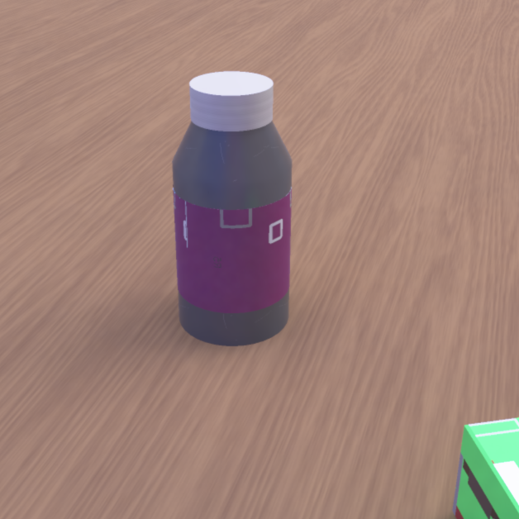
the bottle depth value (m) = 0.284
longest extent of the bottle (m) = 0.104
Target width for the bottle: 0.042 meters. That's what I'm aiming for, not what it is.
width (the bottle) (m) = 0.043
